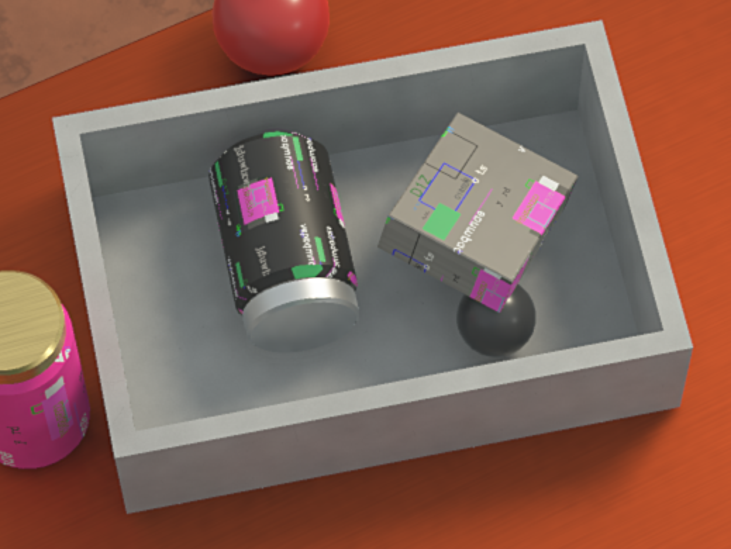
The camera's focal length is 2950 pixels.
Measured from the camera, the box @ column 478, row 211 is 1.55 meters away.
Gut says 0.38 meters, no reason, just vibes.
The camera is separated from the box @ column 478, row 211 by 1.55 meters.
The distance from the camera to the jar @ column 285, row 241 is 1.54 meters.
